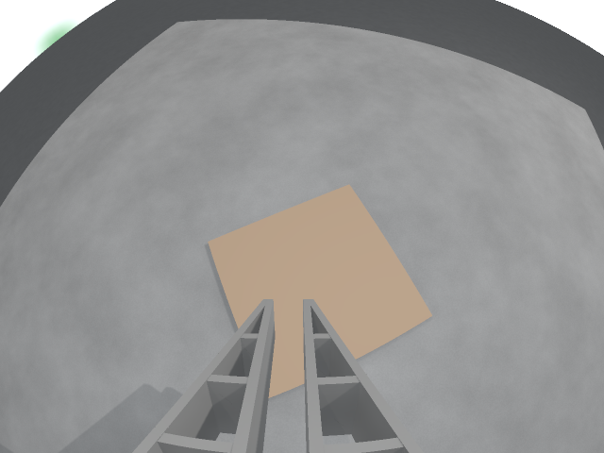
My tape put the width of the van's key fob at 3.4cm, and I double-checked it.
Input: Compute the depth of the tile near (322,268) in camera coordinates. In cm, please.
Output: 16.9cm
